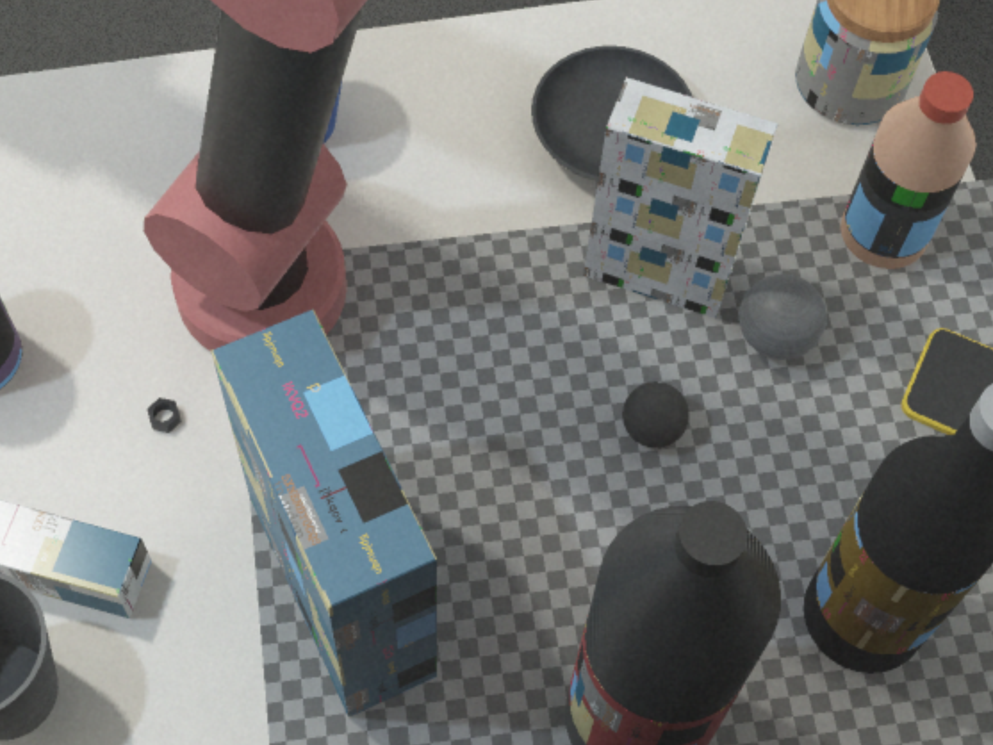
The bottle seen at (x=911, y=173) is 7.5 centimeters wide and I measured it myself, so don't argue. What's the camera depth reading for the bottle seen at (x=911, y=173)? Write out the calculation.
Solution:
True size = 7.5 cm (your figure)
Edge pixels: (870, 148), (955, 190)
Apparent size = √((955 − 870)² + (190 − 148)²) = 95 px
Focal length ≈ 1670 px
Depth = focal length × true size ÷ apparent size = 1670 × 7.5 ÷ 95 = 131.8 cm
